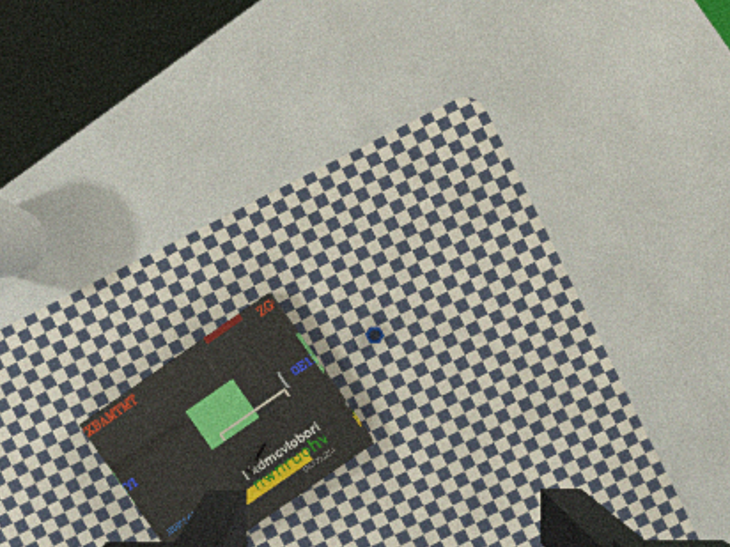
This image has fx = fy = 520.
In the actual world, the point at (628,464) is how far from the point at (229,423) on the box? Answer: 0.309m
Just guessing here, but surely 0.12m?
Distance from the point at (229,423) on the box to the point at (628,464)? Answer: 0.309m
